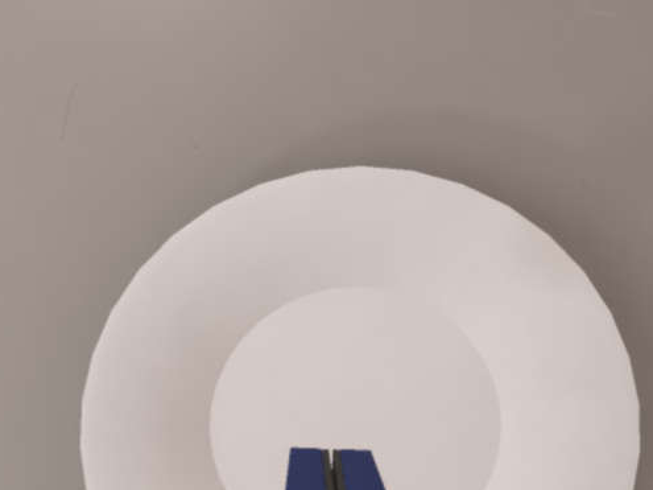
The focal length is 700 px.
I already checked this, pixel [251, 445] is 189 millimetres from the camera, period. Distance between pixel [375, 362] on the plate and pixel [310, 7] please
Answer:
94 millimetres
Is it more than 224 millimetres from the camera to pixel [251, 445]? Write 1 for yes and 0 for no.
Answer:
0
